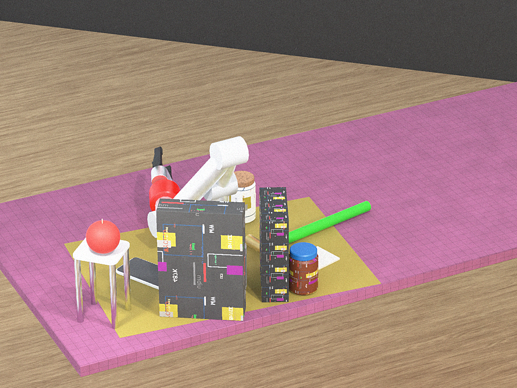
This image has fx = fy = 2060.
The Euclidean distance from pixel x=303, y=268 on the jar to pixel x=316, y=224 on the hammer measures 0.29 m.
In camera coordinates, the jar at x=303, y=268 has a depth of 4.64 m.
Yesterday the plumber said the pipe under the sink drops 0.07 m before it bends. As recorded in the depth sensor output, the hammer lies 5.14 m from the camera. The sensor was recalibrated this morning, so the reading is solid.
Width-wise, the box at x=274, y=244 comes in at 0.07 m.
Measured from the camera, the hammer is 5.14 m away.
